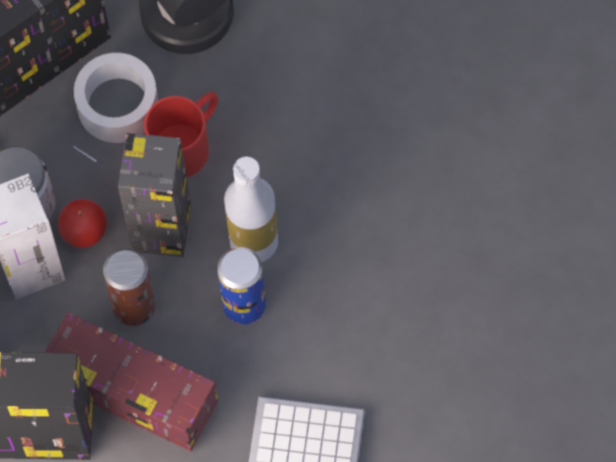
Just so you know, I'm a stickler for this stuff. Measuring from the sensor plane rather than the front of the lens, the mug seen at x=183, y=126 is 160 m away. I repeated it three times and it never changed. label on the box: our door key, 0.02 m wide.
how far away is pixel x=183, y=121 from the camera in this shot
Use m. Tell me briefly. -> Looks like 3.57 m.
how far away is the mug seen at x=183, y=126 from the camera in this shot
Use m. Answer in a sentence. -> About 3.58 m, going by the photo. Is 160 m a typo?
